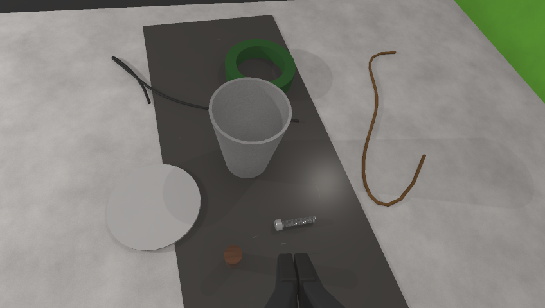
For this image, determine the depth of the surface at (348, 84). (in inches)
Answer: 17.5 inches
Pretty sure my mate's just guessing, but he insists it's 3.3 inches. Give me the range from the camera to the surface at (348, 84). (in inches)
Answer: 17.5 inches
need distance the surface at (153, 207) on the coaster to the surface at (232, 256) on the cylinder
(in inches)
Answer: 4.7 inches
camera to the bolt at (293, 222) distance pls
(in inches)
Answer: 12.3 inches
